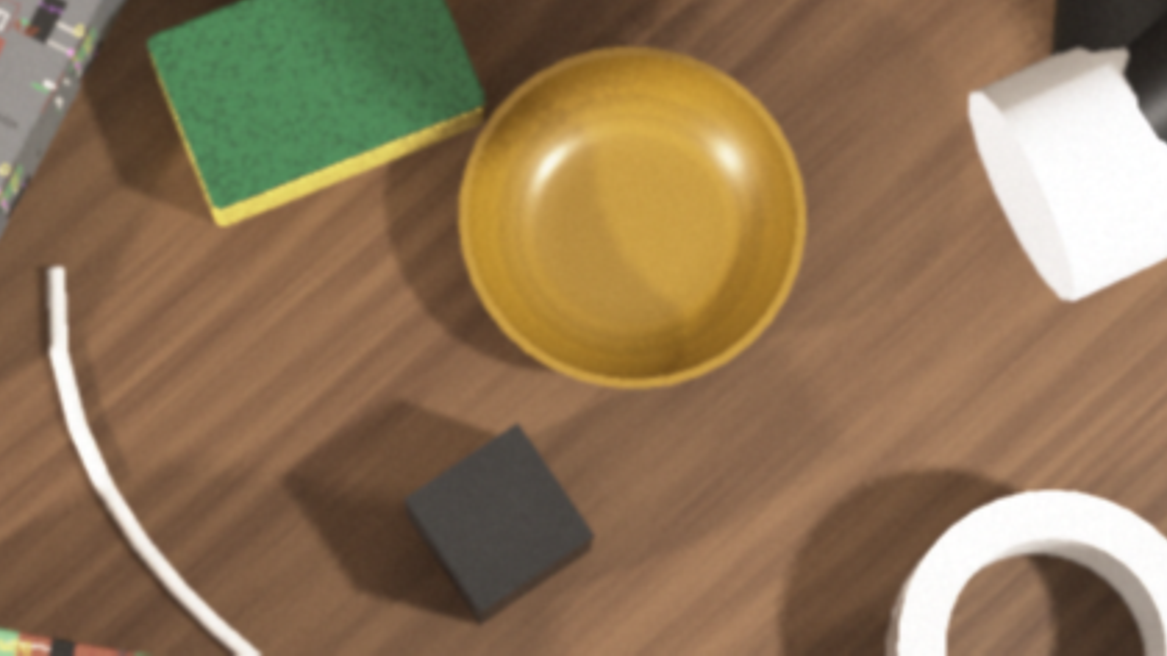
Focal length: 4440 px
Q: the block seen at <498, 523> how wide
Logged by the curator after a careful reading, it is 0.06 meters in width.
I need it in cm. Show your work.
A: True size ≈ 6.0 cm (as stated)
There's nothing to calculate: the width is 6.0 cm.
